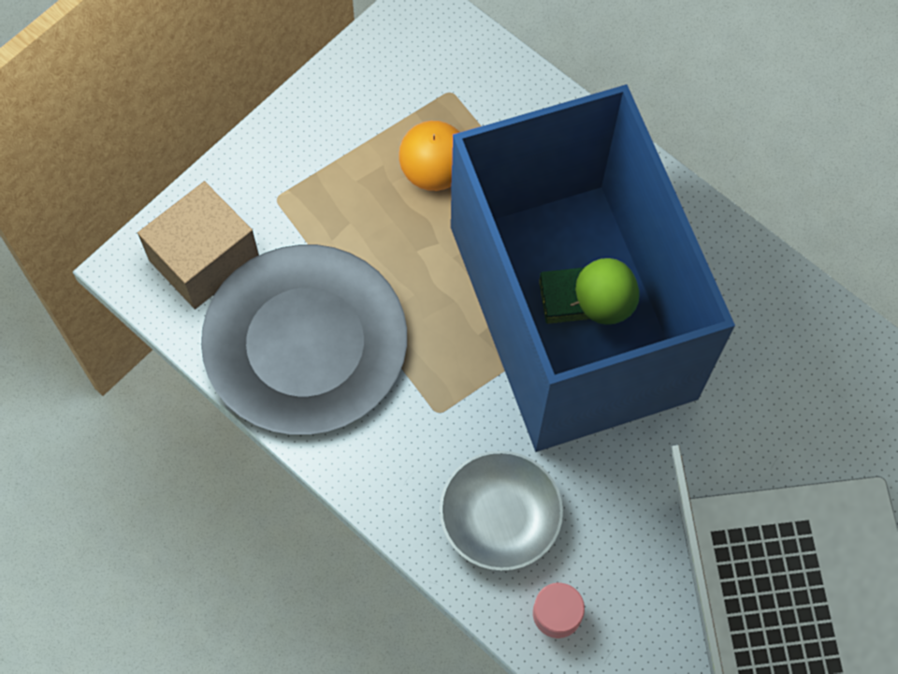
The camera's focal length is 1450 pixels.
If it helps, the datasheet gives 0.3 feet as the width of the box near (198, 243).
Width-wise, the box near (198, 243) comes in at 0.3 feet.
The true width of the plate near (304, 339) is 0.6 feet.
